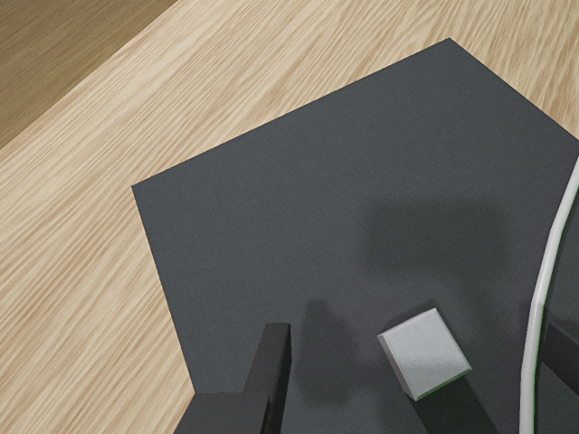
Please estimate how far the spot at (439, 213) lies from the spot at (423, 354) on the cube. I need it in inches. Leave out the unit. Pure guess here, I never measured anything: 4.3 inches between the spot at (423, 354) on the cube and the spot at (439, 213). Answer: 3.7
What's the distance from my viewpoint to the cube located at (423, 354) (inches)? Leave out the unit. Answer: 4.7
